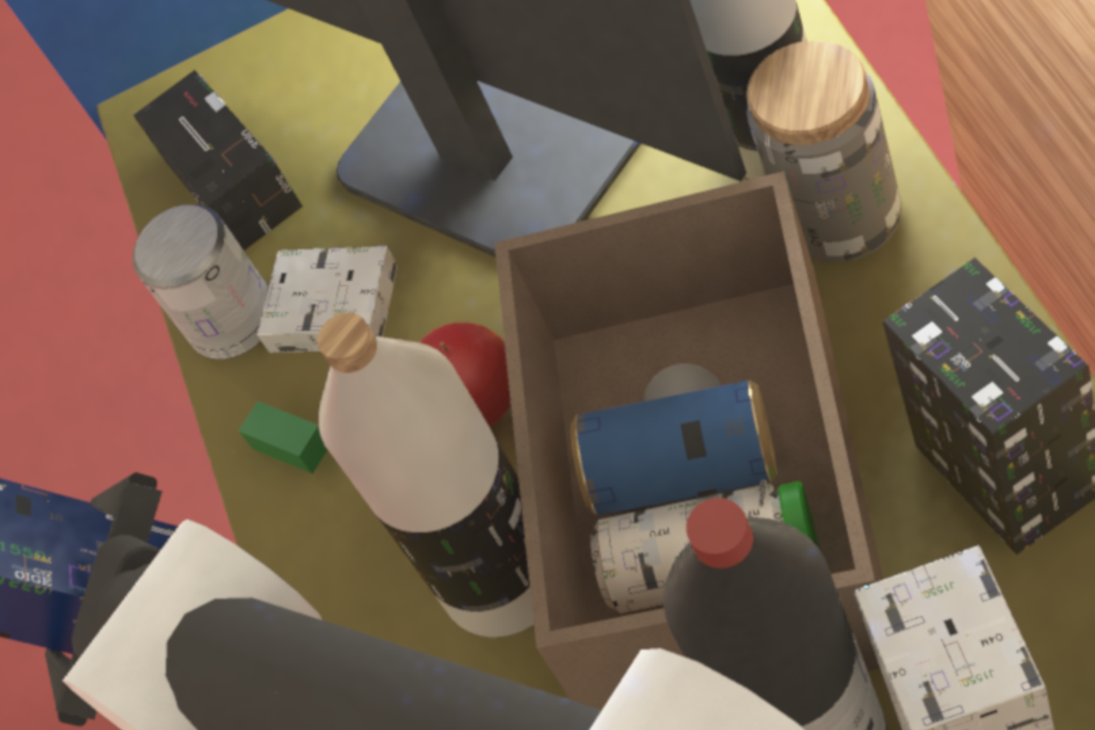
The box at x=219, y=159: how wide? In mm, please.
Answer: 65 mm.
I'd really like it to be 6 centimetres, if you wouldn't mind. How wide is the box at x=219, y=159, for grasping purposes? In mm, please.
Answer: 65 mm.
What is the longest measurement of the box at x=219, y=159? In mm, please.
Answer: 146 mm.
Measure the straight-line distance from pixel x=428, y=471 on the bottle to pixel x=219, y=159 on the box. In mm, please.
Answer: 478 mm.
